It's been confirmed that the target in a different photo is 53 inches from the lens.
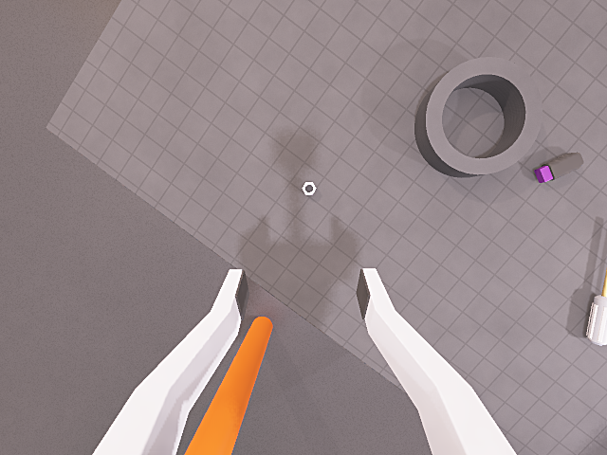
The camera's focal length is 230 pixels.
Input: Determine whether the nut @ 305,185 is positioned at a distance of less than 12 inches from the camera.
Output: yes
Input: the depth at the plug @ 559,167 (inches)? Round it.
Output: 9
